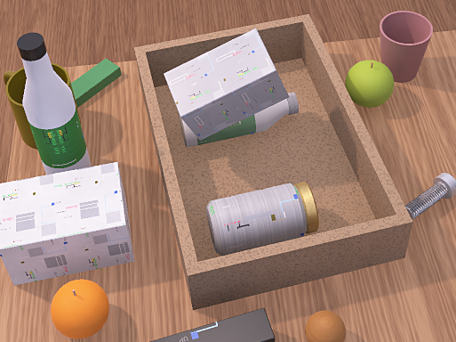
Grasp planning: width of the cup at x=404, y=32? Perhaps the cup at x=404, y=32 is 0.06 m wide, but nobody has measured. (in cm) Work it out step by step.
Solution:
Distance ≈ 107.7 cm
Endpoints: (380, 46), (427, 46)
Size in the image = 427 - 380 = 47 px
Focal length ≈ 770 px
Real size = distance · size in the image / focal length = 107.7 · 47 / 770 = 6.6 cm
